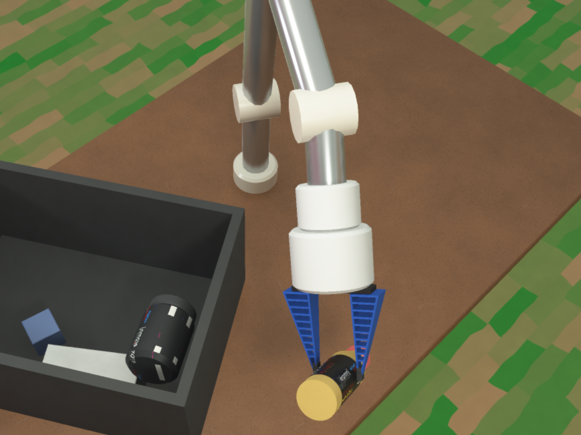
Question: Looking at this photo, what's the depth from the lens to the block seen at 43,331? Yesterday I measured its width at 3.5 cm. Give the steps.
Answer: True size ~ 3.5 cm, as given
Edge pixels: (30, 339), (57, 325)
Apparent size = sqrt((57 - 30)**2 + (339 - 325)**2) = 30 px
Focal length ~ 690 px
Depth = focal length * true size / apparent size = 690 * 3.5 / 30 = 80.5 cm
